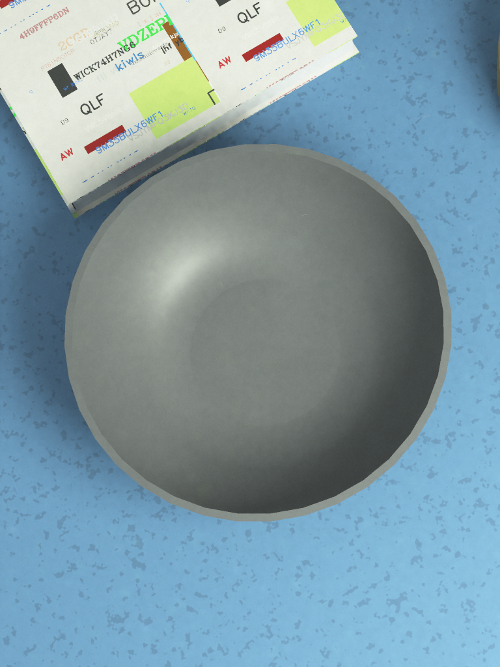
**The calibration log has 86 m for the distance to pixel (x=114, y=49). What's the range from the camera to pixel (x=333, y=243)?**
84 centimeters.

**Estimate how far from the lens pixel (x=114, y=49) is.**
That 86 m doesn't fit this picture. I'd estimate 86 centimeters.

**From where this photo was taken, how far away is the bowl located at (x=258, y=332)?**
84.2 centimeters.

